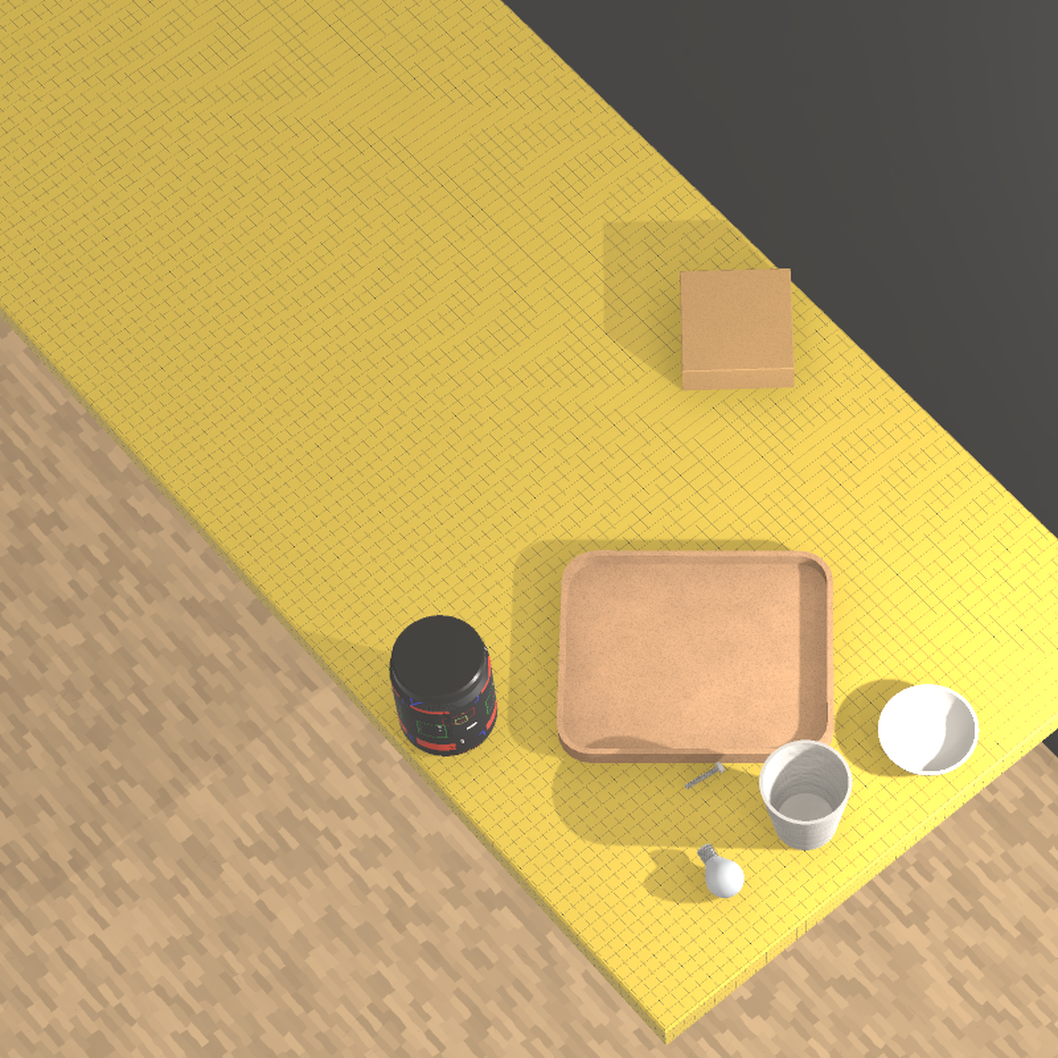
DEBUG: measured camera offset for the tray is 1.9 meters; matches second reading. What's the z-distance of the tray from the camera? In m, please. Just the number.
1.9
